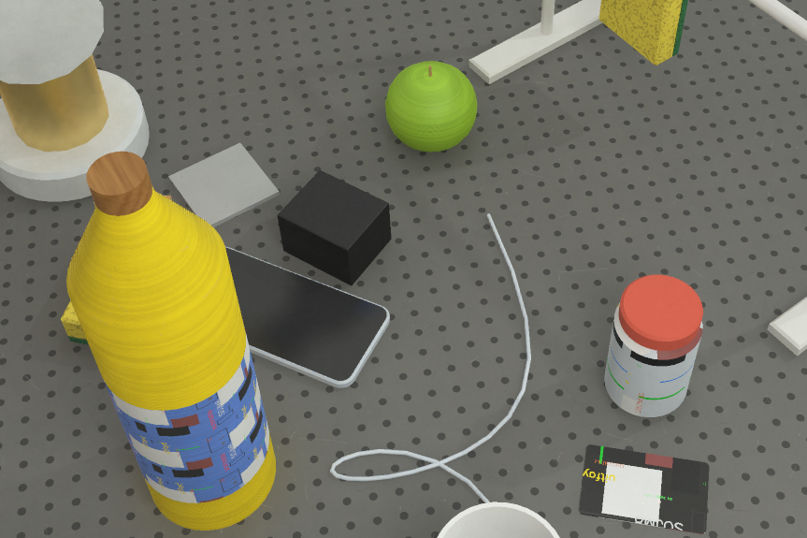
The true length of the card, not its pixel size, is 8.5 cm.
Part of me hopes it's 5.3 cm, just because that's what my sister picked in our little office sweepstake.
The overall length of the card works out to 8.5 cm.
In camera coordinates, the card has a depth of 83.2 cm.
